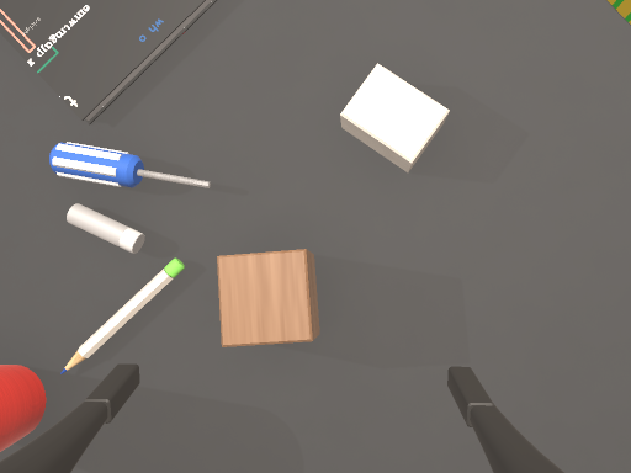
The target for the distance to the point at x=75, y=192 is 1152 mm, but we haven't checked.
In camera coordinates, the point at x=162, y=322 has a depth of 348 mm.
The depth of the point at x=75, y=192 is 362 mm.
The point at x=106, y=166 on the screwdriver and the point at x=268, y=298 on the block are 140 mm apart.
